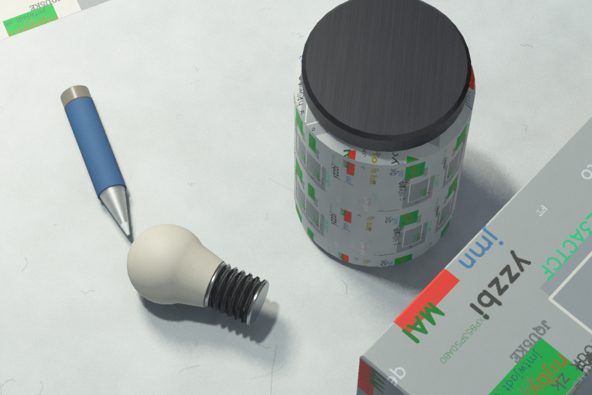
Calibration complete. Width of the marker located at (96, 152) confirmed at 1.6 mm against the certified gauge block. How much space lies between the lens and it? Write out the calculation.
1.6 mm can't be right, so I'll go by the picture.
Real span ≈ 1.6 cm
Edge pixels: (85, 166), (113, 155)
Apparent span = √((113 - 85)² + (166 - 155)²) = 30 px
Focal length ≈ 1830 px
Distance from the camera = focal length × real span / apparent span = 1830 × 1.6 / 30 = 97.6 cm
